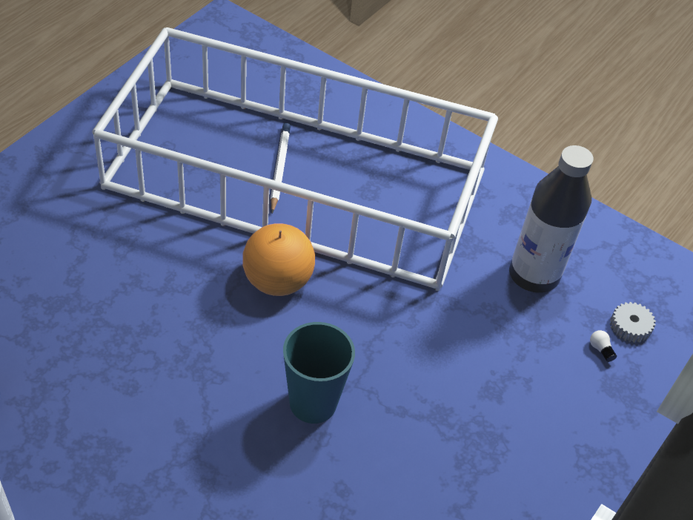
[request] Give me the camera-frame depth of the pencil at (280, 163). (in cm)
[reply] 123.1cm.
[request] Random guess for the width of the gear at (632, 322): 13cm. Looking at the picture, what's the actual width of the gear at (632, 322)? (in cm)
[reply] 4.3cm.
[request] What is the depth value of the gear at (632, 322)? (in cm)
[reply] 109.4cm.
